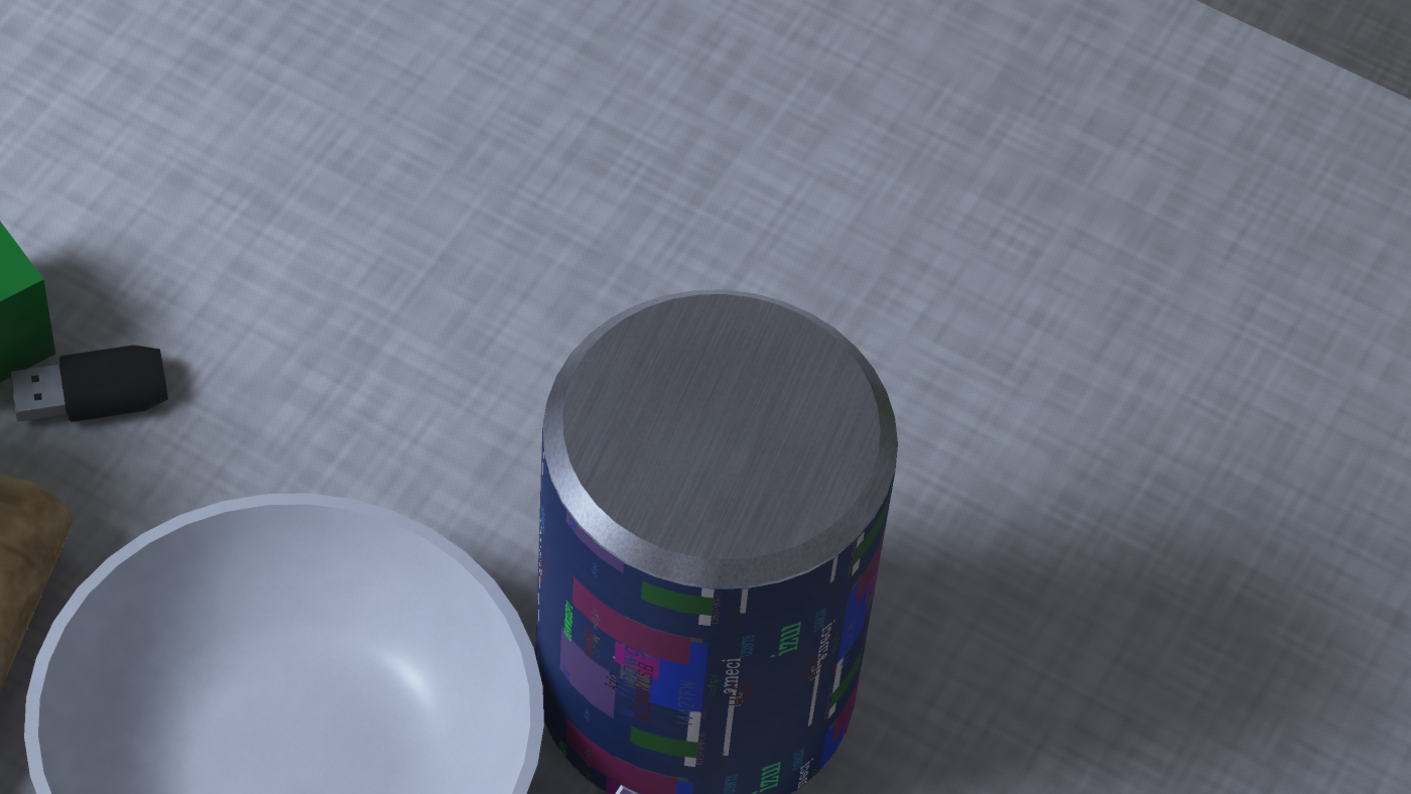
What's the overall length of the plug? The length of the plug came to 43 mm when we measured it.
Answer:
43 mm
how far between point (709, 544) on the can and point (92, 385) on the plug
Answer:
241 mm
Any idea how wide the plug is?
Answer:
20 mm
